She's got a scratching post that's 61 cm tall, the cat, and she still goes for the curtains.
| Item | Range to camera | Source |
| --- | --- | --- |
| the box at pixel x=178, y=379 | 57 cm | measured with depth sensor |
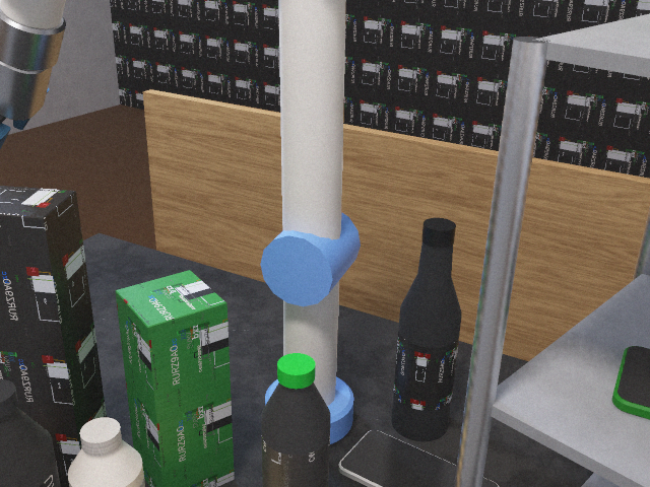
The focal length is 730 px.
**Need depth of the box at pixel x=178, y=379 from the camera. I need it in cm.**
57 cm

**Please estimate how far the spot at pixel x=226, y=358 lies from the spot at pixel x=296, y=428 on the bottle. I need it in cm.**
9 cm

